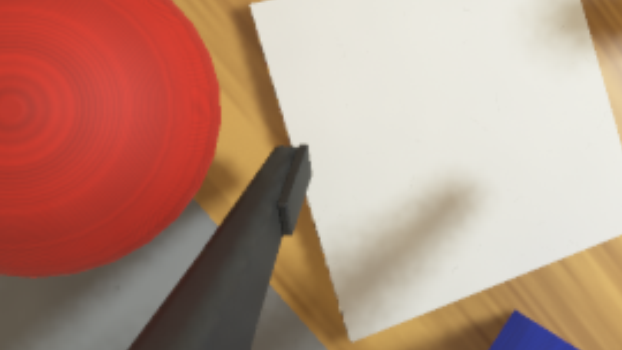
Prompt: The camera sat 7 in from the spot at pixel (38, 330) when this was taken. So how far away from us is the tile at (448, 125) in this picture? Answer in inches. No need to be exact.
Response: 7

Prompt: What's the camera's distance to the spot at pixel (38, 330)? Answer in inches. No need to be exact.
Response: 7

